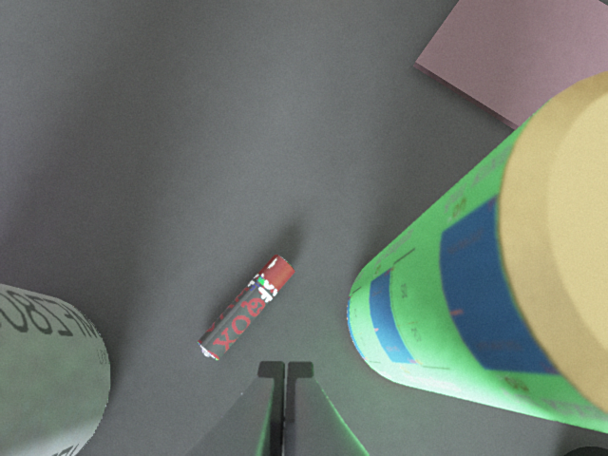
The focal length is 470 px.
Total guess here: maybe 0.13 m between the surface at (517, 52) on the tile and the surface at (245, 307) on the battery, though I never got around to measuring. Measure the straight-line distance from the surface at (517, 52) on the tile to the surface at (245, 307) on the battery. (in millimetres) Approx. 170 mm
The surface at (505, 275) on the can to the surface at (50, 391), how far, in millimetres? Approx. 117 mm
